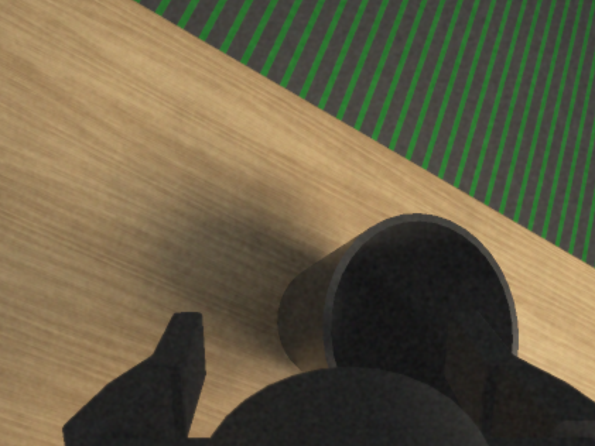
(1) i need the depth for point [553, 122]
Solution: 49.6in
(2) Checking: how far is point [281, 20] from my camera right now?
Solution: 39.3in
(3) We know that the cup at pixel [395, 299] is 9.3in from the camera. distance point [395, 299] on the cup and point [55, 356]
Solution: 6.1in
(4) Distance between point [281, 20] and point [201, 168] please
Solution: 34.3in
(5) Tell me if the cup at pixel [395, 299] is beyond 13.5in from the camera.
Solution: Nope
